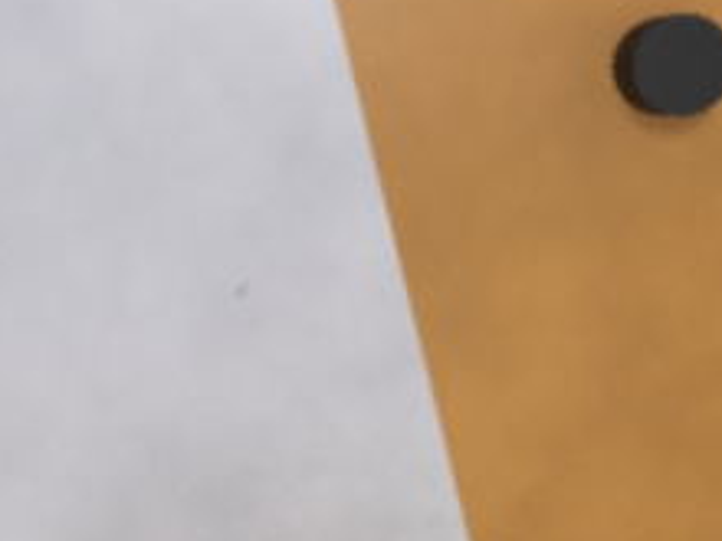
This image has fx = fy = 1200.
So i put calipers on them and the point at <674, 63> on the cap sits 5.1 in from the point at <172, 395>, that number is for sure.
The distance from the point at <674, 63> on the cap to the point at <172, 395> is 5.1 in.
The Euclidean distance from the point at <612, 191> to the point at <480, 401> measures 2.2 in.
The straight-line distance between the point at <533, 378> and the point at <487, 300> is 0.8 in.
